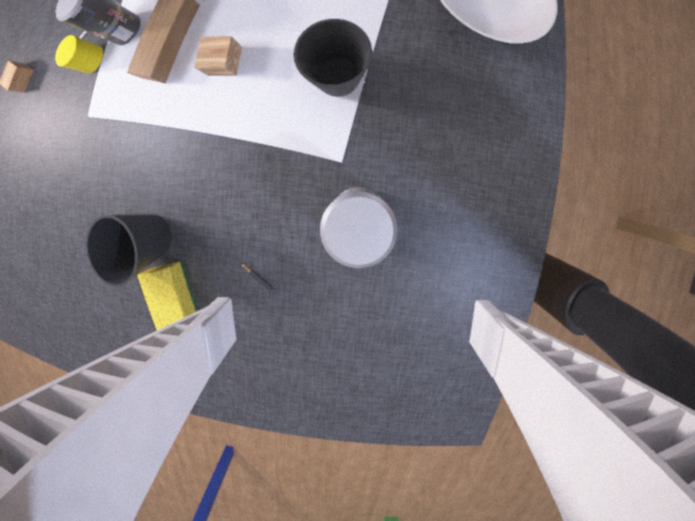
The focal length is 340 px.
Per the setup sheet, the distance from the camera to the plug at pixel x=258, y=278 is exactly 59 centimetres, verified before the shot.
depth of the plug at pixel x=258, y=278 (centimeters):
59
